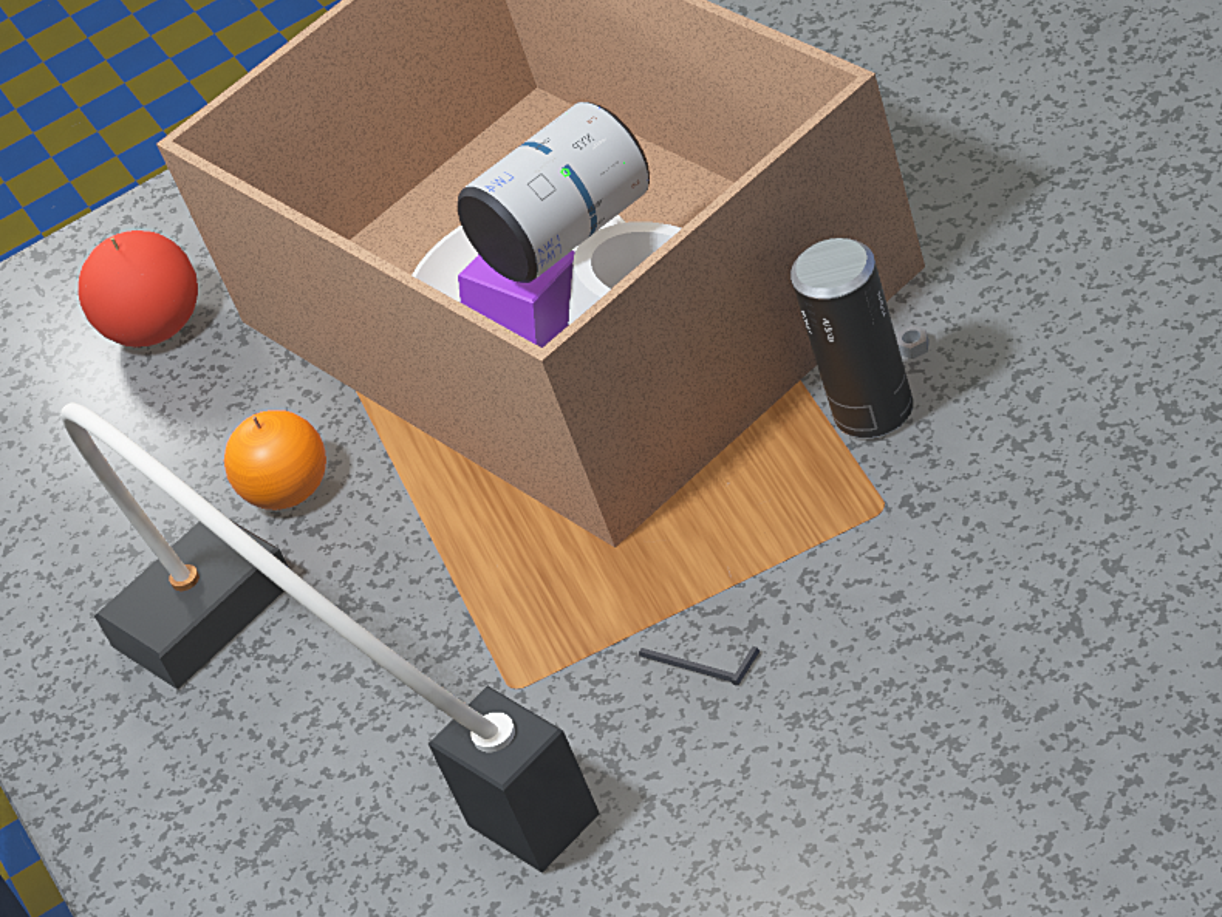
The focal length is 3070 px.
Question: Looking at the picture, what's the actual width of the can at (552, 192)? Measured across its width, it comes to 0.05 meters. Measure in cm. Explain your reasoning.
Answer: Physical size: about 5.0 cm (given)
Answer: 5.0 cm
